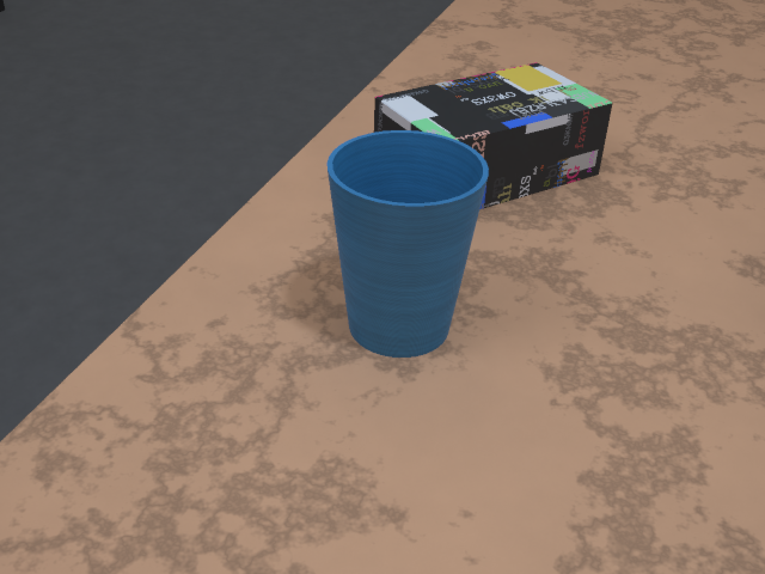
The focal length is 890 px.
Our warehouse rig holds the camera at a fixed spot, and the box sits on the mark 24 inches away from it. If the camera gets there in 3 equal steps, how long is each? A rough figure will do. 8 inches.
